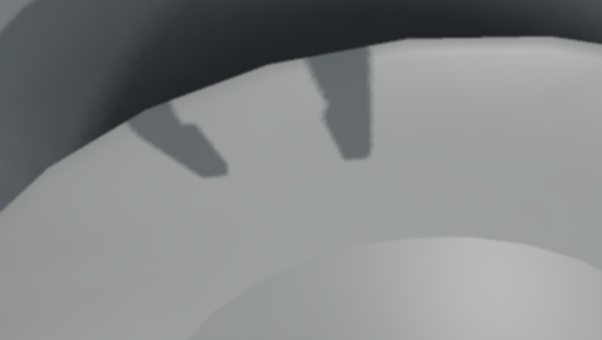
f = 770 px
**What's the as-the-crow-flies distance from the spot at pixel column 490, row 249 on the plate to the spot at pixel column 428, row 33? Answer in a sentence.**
Taking depth into account, the spot at pixel column 490, row 249 on the plate and the spot at pixel column 428, row 33 are 50 mm apart.

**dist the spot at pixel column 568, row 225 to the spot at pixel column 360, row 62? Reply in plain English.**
Straight-line distance, the spot at pixel column 568, row 225 to the spot at pixel column 360, row 62: 64 mm.

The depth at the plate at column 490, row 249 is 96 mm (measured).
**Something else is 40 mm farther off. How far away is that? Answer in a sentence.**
That would be 136 mm.

